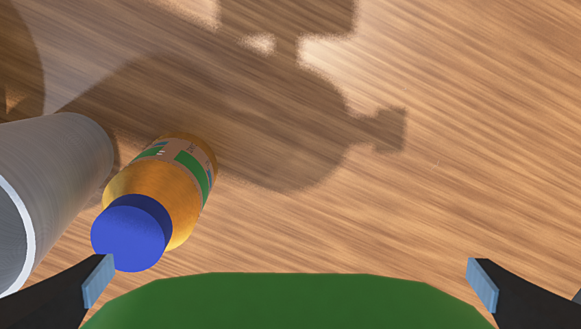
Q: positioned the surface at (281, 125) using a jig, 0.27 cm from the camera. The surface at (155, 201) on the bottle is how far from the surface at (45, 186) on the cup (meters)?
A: Around 0.043m.
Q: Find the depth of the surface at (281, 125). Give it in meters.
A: About 0.265m, going by the photo. Is 0.27 cm a typo?
